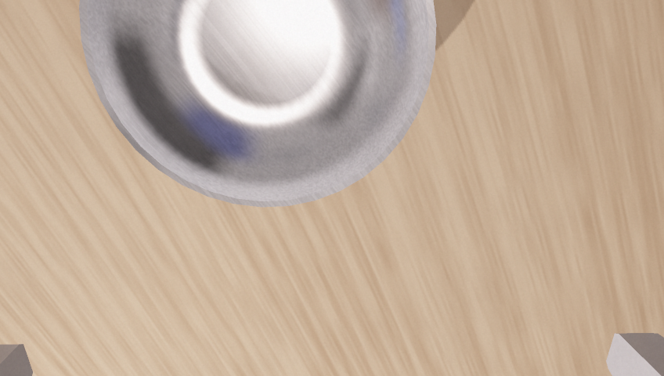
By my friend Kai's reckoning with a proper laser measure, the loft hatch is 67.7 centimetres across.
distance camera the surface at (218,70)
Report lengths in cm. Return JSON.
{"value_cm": 23.5}
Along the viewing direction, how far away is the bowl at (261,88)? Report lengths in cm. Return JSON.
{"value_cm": 23.9}
